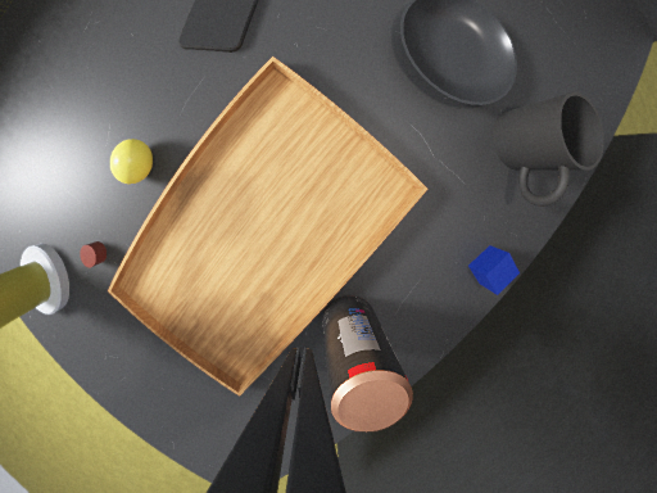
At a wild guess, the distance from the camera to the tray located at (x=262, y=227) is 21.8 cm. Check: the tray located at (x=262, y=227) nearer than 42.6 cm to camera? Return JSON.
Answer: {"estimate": true}
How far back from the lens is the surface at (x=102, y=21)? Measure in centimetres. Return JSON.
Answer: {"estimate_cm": 21.1}
